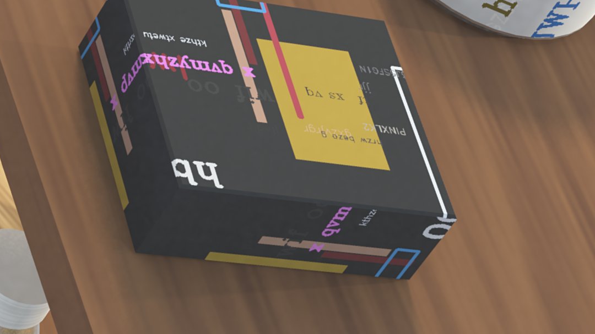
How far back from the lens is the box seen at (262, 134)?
about 746 millimetres
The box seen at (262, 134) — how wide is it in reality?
about 91 millimetres
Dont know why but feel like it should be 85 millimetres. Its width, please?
about 91 millimetres
